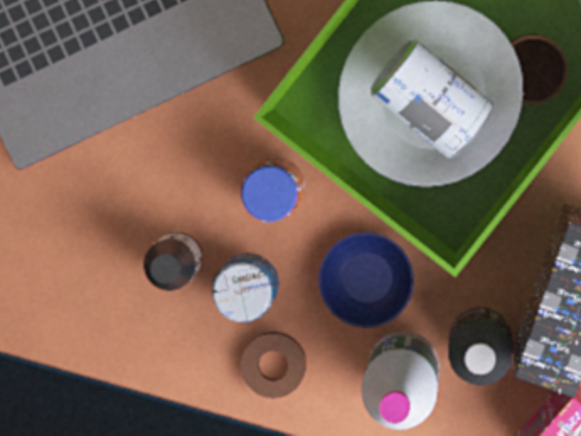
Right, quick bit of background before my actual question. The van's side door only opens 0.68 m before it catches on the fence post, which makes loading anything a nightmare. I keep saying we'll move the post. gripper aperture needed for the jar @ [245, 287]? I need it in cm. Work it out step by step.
Distance ~ 304.9 cm
Endpoints: (221, 312), (270, 263)
Span in pixels = sqrt((270 - 221)**2 + (312 - 263)**2) = 69 px
Focal length ~ 2930 px
Actual span = distance * span in pixels / focal length = 304.9 * 69 / 2930 = 7.2 cm
